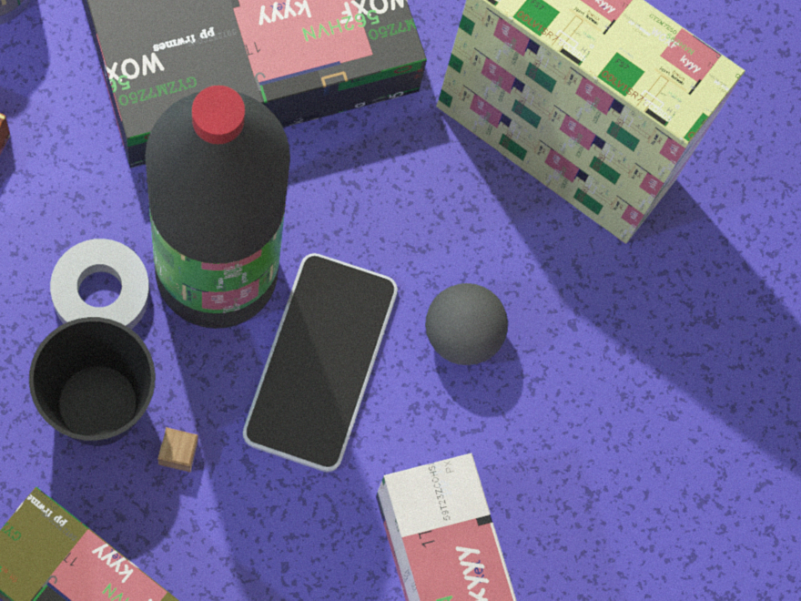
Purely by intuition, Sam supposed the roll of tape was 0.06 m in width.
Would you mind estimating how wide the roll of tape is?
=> Approximately 0.07 m.
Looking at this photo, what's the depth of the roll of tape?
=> Approximately 1.48 m.
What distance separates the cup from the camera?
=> Approximately 1.47 m.
